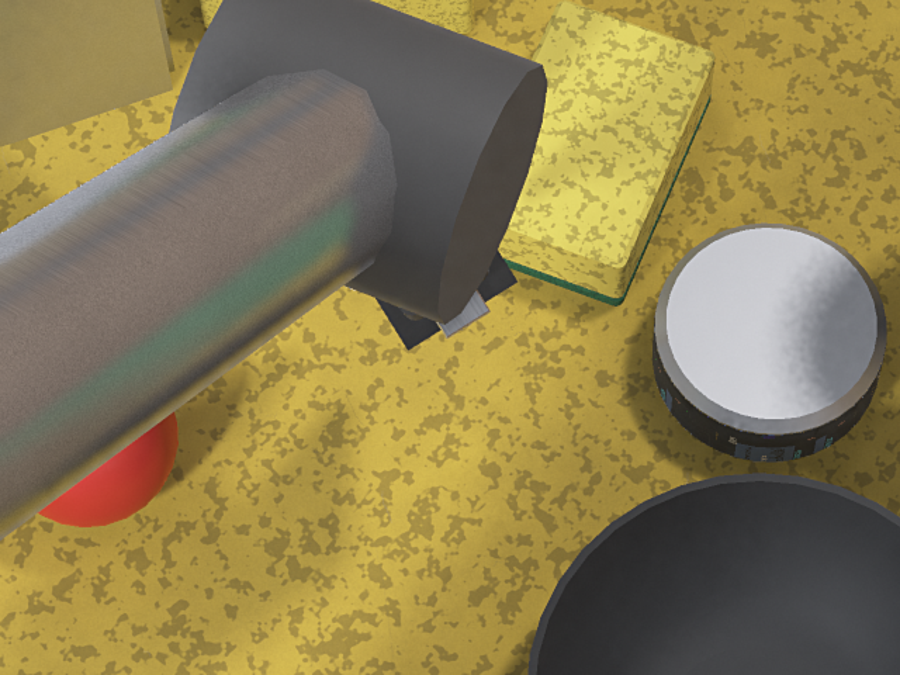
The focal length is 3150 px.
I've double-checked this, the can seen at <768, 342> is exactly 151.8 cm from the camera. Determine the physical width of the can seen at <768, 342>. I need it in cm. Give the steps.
Distance from the camera ≈ 151.8 cm (from the question)
Opposite edges: (654, 319), (881, 365)
Size in pixels = √((881 − 654)² + (365 − 319)²) = 232 px
Physical size = distance from the camera × size in pixels ÷ focal length = 151.8 × 232 ÷ 3150 = 11.2 cm
